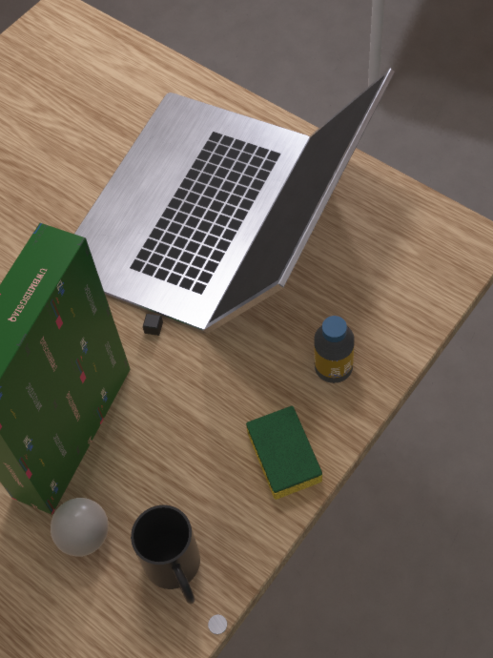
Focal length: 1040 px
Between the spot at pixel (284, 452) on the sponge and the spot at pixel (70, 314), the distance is 31.9 cm.
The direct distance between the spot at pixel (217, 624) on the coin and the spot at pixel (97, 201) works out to 62.2 cm.
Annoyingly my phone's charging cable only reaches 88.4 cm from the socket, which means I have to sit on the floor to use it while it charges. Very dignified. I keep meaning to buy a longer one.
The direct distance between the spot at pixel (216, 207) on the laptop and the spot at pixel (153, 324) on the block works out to 21 cm.
